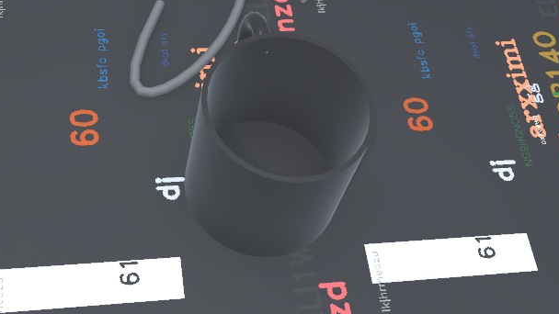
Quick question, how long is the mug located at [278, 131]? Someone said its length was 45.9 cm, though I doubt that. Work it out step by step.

Depth: about 53.7 cm
Opposite edges: (220, 243), (321, 42)
Size in pixels = sqrt((321 - 220)^2 + (243 - 42)^2) = 225 px
Focal length: about 970 px
Actual size = depth * size in pixels / focal length = 53.7 * 225 / 970 = 12.5 cm
